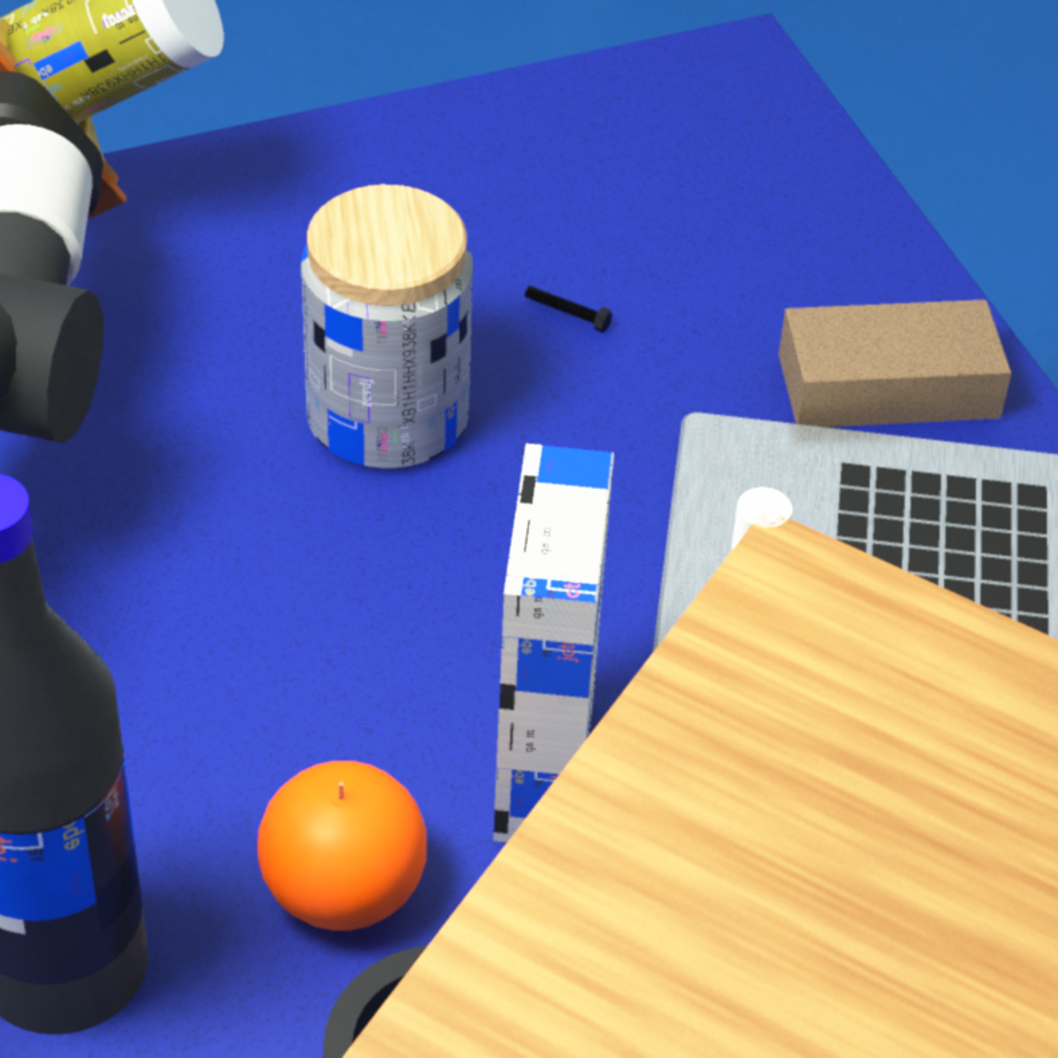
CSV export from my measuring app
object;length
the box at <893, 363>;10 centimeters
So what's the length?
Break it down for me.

True span ~ 10.0 cm (your figure)
Answer: 10.0 cm
